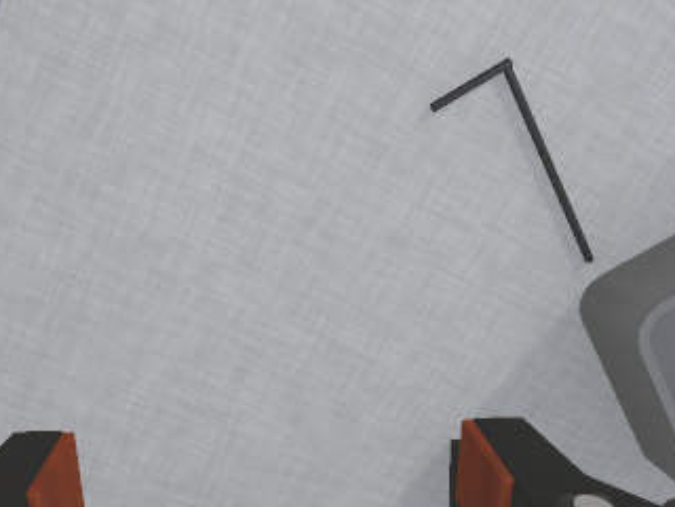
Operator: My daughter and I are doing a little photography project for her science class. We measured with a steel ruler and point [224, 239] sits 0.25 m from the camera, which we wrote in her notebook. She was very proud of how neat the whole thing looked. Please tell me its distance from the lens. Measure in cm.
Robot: 25cm
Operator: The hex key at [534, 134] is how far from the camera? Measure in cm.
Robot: about 26.2cm
